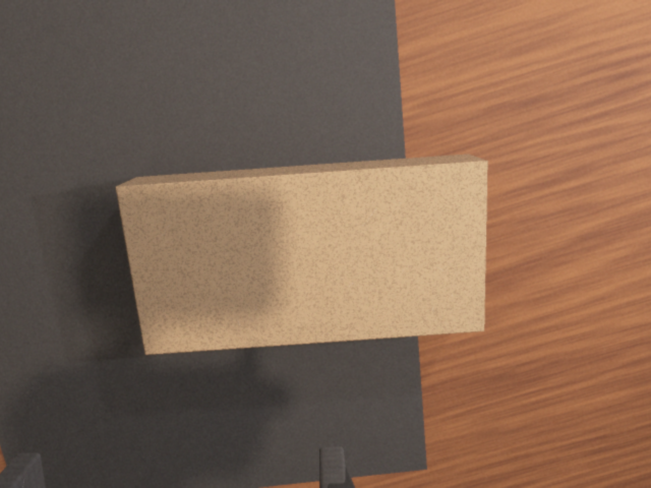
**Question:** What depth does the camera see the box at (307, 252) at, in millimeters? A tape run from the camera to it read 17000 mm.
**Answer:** I think there's been a mix-up: it looks like 314 mm, not 17000 mm.

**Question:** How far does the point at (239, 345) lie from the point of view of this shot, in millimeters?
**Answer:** It's 330 mm away.

